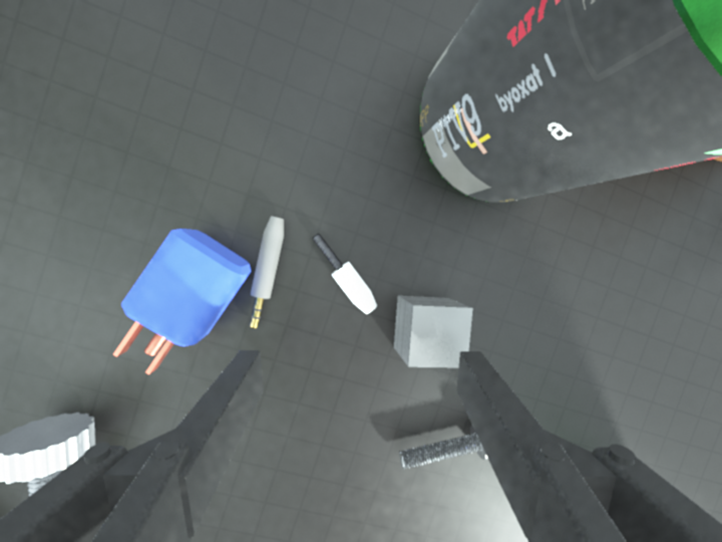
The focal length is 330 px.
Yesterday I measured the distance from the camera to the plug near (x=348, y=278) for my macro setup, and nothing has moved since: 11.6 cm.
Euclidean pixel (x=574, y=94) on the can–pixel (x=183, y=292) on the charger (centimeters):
10.2
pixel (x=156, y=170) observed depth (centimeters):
11.2
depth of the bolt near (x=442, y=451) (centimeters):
12.6
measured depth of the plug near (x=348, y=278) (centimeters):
11.6
